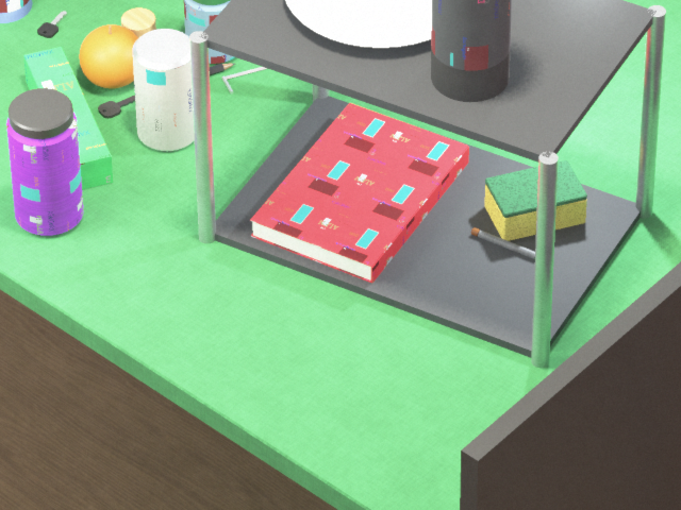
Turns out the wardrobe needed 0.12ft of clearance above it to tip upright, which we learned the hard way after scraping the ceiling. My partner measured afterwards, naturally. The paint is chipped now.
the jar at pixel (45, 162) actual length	0.5ft
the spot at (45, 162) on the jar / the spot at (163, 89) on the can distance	0.6ft
